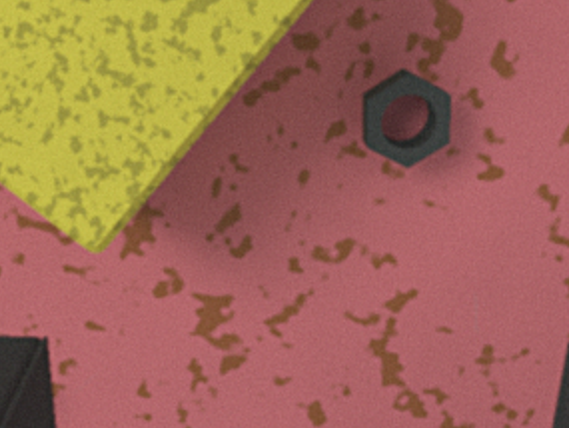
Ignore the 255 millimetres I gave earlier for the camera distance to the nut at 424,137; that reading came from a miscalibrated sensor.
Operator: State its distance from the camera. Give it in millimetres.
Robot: 201
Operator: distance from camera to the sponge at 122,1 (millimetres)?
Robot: 157
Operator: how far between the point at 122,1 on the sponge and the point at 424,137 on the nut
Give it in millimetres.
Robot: 81
